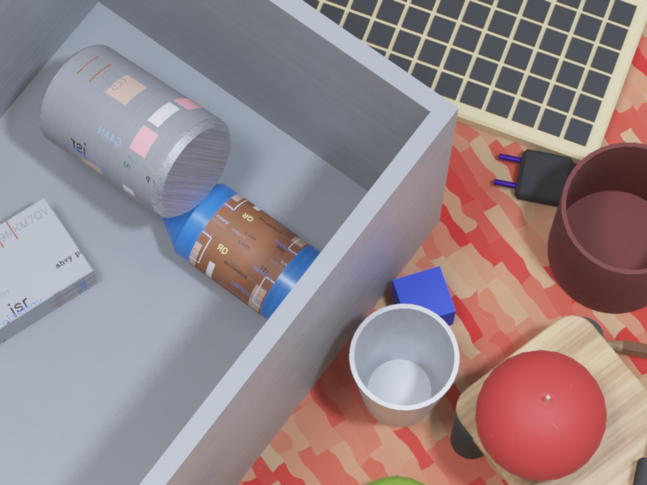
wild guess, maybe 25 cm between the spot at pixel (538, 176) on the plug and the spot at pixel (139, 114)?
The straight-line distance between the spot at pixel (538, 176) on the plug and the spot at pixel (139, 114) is 29 cm.
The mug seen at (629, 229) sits 159 cm from the camera.
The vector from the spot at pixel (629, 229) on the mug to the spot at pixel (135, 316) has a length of 34 cm.
